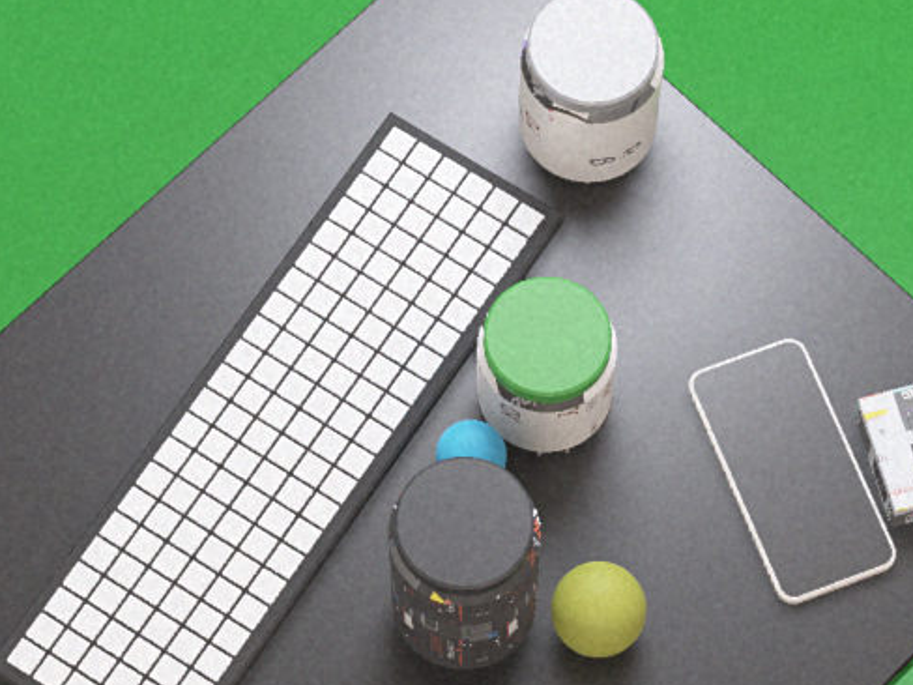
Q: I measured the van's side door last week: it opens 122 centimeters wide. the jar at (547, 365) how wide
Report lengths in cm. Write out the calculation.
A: Depth: about 229.0 cm
Endpoints: (478, 366), (614, 366)
Size in pixels = 614 - 478 = 136 px
Focal length: about 3880 px
Actual size = depth * size in pixels / focal length = 229.0 * 136 / 3880 = 8.0 cm
